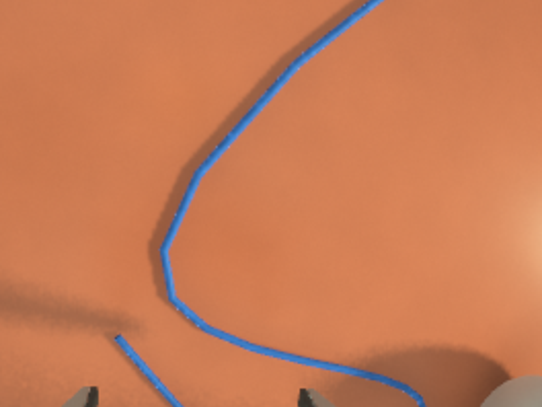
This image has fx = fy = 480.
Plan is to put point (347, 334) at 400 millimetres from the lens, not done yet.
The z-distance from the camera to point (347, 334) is 193 millimetres.
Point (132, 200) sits 167 millimetres from the camera.
